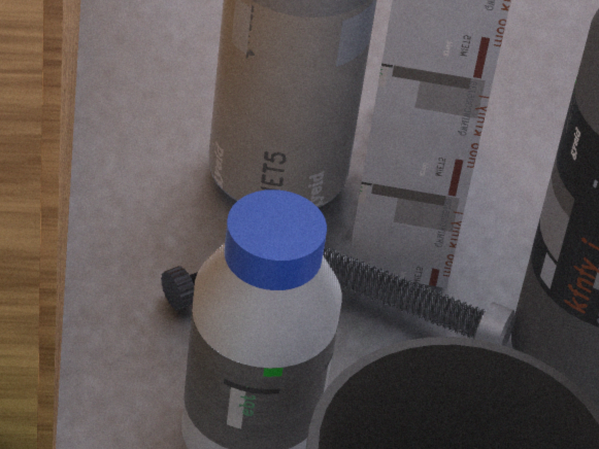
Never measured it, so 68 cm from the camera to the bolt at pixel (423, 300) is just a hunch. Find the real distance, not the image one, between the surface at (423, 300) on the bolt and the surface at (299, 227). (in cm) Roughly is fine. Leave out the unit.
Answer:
11
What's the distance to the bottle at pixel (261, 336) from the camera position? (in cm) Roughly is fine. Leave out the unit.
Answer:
61
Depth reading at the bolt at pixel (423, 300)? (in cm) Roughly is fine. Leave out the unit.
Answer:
70
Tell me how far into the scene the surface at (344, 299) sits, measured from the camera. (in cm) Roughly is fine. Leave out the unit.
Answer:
72
